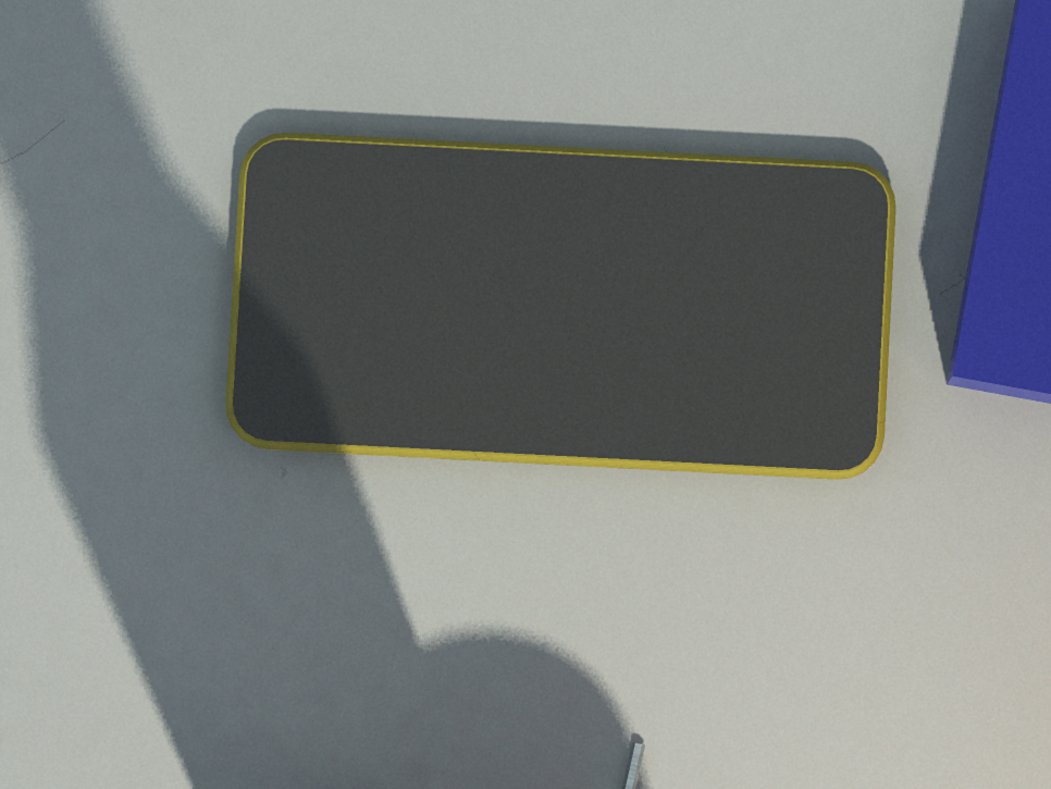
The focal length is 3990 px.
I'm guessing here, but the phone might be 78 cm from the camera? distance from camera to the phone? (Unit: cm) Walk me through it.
Real size ~ 16.0 cm
Edges: (233, 288), (889, 323)
Size in pixels = sqrt((889 - 233)**2 + (323 - 288)**2) = 657 px
Depth = focal length * real size / size in pixels = 3990 * 16.0 / 657 = 97.2 cm
